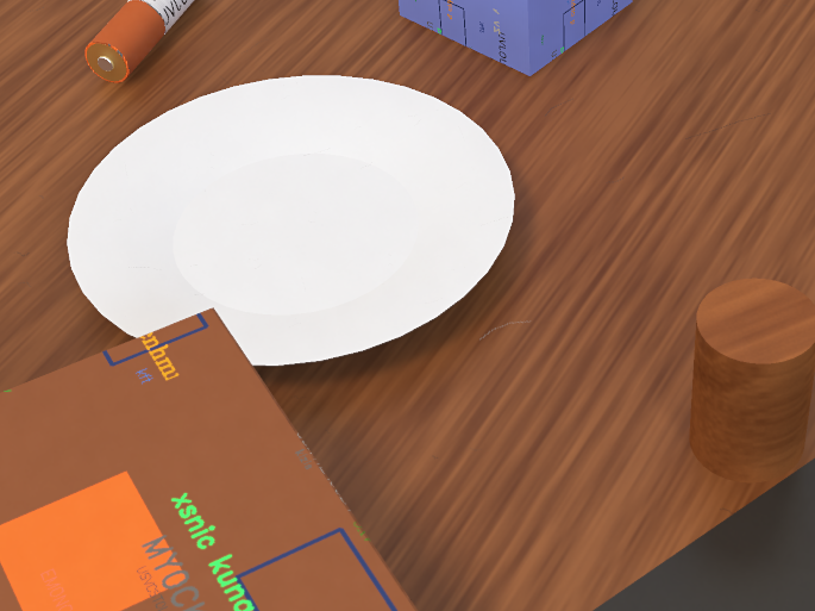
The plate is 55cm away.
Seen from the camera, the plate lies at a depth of 55cm.
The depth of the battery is 61.7cm.
